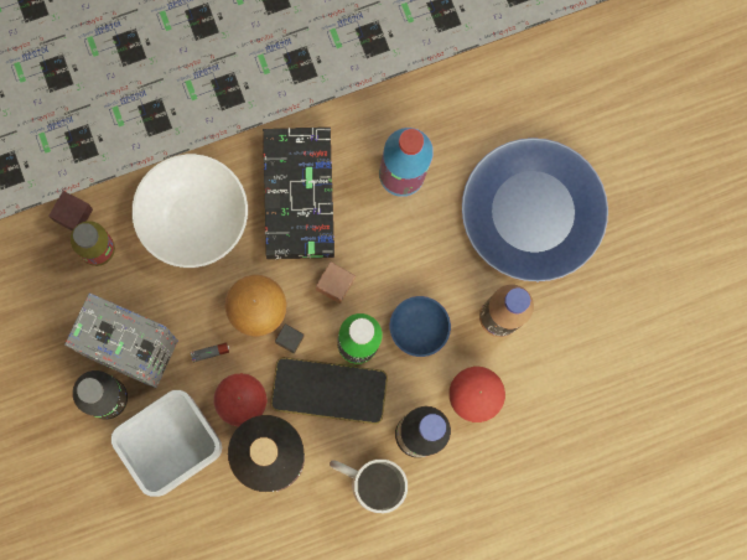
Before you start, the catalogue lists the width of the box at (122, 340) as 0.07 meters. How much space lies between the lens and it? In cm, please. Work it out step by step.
Real size = 7.0 cm, as given
Opposite edges: (110, 366), (134, 312)
Apparent size = sqrt((134 - 110)**2 + (366 - 312)**2) = 59 px
Focal length ~ 1390 px
Distance = focal length * real size / apparent size = 1390 * 7.0 / 59 = 164.9 cm
